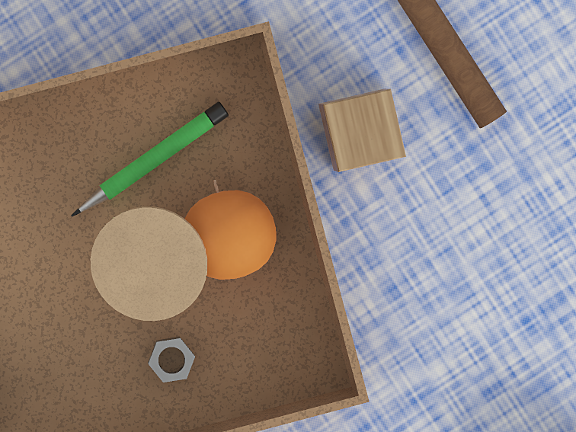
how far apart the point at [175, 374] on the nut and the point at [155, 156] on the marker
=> approximately 0.17m
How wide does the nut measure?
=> approximately 0.03m
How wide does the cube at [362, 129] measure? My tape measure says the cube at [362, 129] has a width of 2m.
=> I think there's been a mix-up: it looks like 0.06m, not 2m.
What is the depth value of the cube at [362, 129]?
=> approximately 2.57m
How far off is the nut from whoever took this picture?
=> approximately 2.61m
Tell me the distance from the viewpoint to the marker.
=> approximately 2.61m
